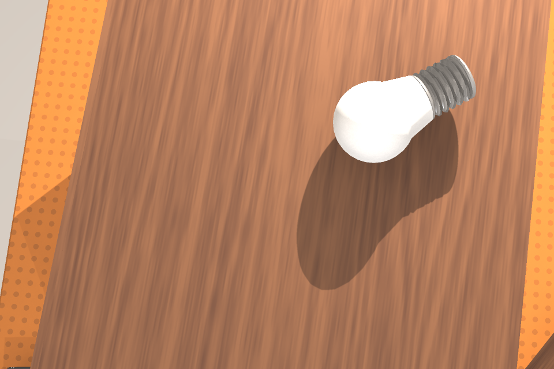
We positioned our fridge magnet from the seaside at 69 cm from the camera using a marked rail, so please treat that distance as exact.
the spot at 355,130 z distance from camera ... 40 cm
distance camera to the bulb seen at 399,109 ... 40 cm
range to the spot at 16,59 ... 150 cm
